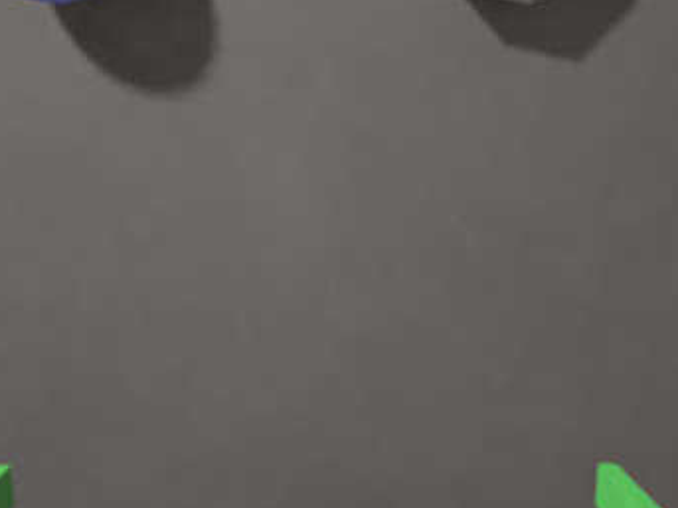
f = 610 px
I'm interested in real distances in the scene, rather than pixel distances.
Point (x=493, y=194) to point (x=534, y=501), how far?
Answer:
0.111 meters
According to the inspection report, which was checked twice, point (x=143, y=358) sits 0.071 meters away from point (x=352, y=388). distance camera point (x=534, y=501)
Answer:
0.214 meters
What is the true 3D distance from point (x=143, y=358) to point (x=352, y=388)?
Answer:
0.071 meters
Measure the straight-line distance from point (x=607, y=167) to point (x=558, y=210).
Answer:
0.02 meters
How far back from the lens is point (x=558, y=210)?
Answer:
0.186 meters
